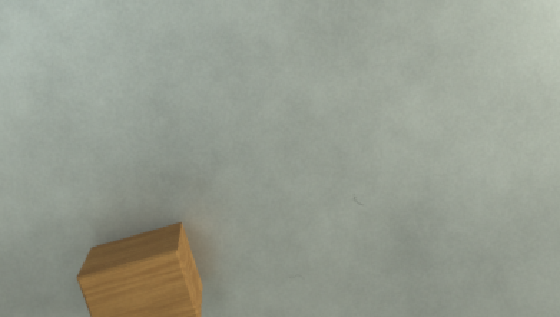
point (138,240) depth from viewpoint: 0.22m.
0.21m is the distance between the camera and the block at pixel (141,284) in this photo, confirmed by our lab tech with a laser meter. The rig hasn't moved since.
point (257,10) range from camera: 0.22m.
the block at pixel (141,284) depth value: 0.21m.
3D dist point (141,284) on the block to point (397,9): 0.12m.
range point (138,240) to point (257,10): 0.08m.
